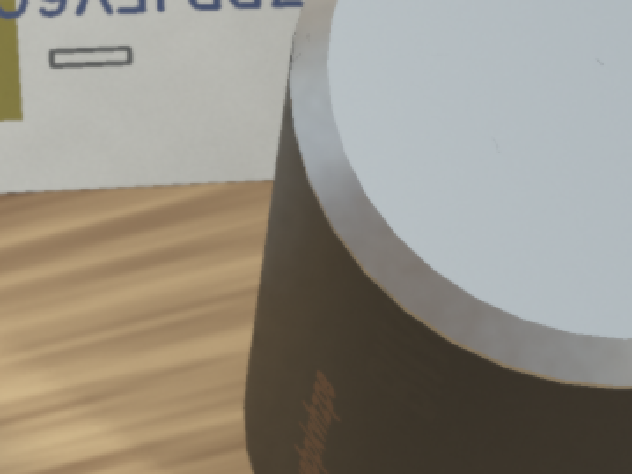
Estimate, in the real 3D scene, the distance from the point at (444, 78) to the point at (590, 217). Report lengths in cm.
around 2.4 centimetres
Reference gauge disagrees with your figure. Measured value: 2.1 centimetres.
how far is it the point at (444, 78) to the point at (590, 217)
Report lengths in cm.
2.1 centimetres
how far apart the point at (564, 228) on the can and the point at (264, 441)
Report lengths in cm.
around 8.2 centimetres
